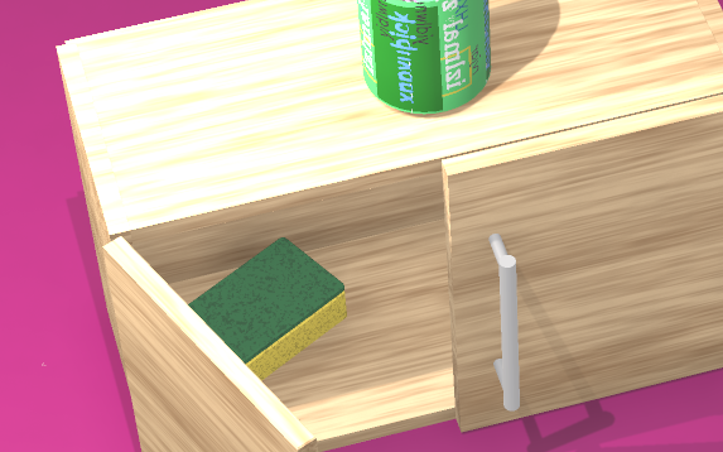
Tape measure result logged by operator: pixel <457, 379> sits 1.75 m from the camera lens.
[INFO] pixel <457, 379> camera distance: 1.75 m
